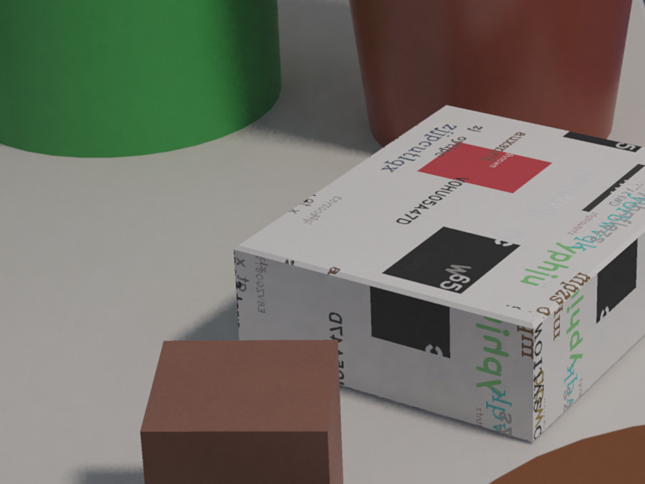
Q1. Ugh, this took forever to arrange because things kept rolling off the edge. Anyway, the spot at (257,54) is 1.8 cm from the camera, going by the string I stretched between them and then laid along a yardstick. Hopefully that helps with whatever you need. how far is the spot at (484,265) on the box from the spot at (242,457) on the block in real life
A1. around 8.5 cm

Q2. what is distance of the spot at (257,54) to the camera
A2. Roughly 57.1 cm. The 1.8 cm figure must have the wrong number or unit.

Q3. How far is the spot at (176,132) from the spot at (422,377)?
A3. around 14.9 cm

